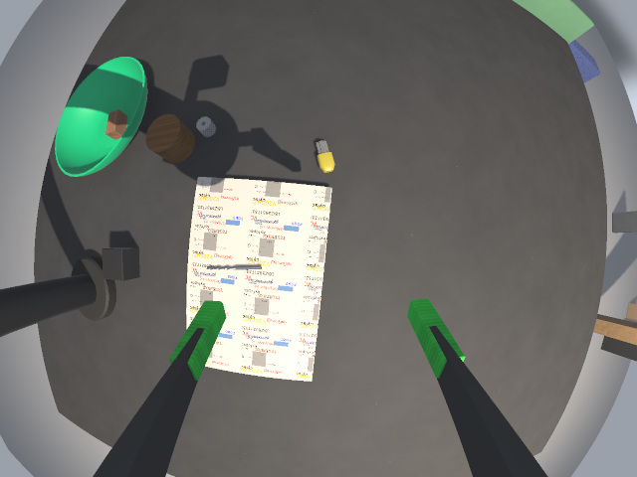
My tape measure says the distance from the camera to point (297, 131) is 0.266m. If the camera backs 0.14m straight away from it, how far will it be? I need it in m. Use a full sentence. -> That comes to 0.406m.
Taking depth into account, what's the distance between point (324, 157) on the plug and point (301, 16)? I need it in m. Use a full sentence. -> As the crow flies, point (324, 157) on the plug to point (301, 16) is 0.241m.
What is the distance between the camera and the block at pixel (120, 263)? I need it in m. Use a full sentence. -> The camera is separated from the block at pixel (120, 263) by 0.219m.
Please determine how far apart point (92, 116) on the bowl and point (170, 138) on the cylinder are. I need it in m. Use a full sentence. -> From point (92, 116) on the bowl to point (170, 138) on the cylinder it is 0.202m.
